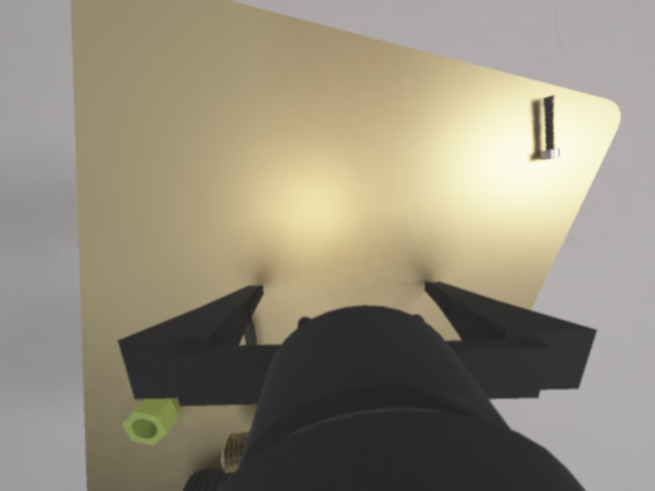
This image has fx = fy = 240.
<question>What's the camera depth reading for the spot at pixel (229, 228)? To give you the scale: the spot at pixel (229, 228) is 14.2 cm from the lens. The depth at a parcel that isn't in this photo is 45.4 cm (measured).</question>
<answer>14.2 cm</answer>
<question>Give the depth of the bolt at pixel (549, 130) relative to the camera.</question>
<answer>12.3 cm</answer>
